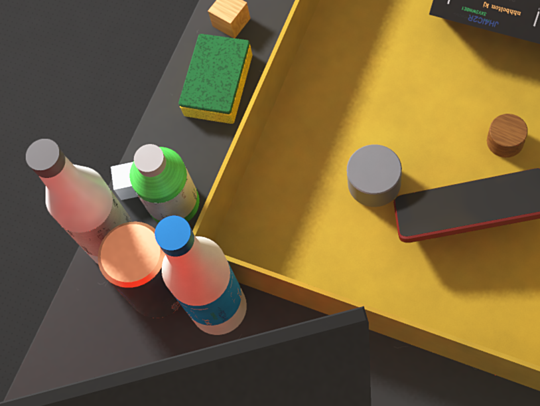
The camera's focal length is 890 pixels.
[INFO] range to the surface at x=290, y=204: 38.3in
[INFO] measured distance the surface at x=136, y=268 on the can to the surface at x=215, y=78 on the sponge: 10.8in
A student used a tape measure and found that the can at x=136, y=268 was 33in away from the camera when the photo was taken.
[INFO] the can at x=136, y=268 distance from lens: 33in
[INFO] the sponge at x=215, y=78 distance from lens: 39.8in
